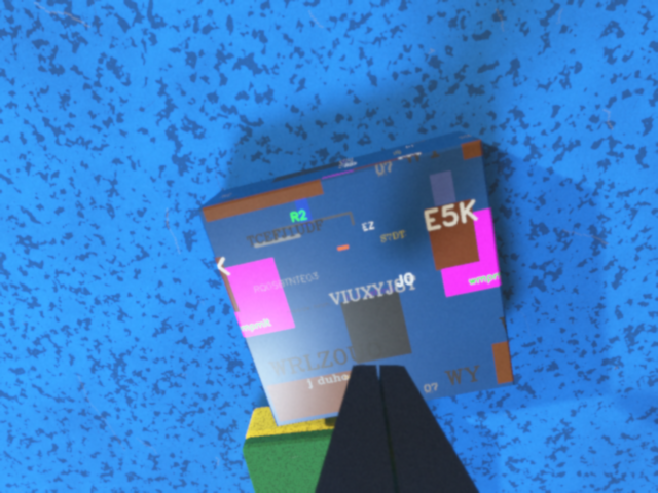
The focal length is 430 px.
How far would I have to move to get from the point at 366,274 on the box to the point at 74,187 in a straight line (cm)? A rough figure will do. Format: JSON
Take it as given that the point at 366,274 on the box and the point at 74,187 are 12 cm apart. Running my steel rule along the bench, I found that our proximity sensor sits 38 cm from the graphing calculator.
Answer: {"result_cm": 12}
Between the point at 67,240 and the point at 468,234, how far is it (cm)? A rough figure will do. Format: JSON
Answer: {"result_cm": 16}
